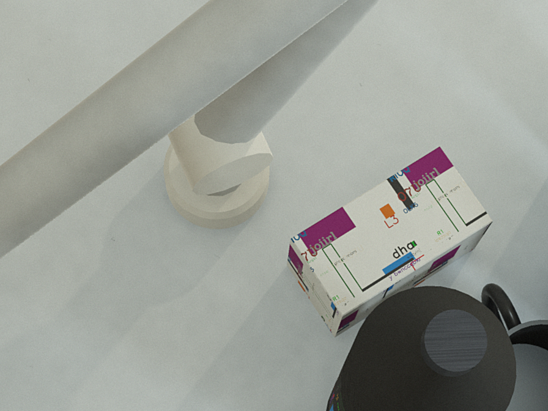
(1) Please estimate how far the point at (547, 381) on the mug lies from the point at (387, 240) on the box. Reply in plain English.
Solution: Looks like 161 mm.
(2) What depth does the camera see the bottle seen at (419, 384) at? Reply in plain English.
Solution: It's 687 mm away.
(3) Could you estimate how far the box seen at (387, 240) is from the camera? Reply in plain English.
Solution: Approximately 912 mm.
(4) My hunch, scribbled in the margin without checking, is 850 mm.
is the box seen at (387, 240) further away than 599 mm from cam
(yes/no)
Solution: yes
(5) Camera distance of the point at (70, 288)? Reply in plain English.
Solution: It's about 977 mm away.
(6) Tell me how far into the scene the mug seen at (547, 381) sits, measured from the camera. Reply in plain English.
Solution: Maybe 963 mm.
